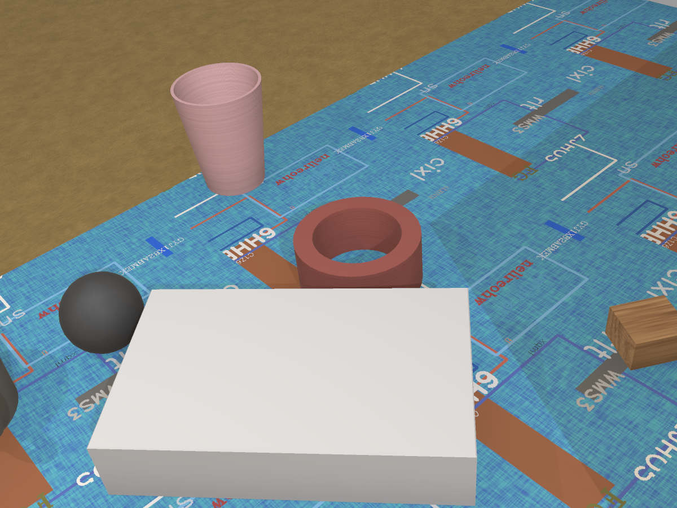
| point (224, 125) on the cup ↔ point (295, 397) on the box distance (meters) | 0.321 |
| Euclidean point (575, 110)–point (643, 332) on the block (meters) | 0.377 |
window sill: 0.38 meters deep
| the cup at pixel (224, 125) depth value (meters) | 0.742 |
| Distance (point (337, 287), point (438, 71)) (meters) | 0.451 |
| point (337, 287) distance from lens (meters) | 0.628 |
